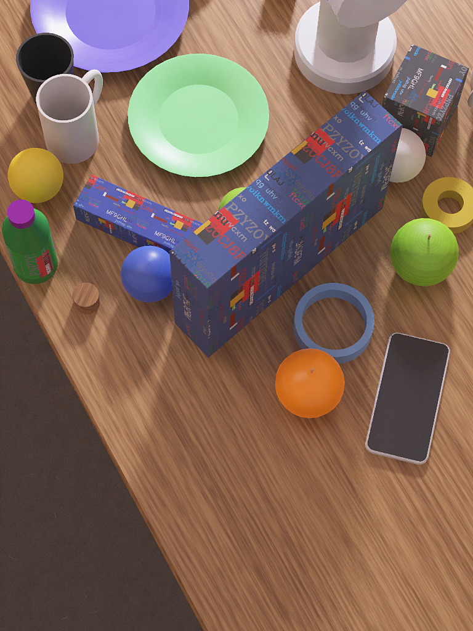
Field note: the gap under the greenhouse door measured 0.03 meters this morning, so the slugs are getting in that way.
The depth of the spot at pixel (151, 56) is 1.79 meters.
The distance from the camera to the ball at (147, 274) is 1.63 meters.
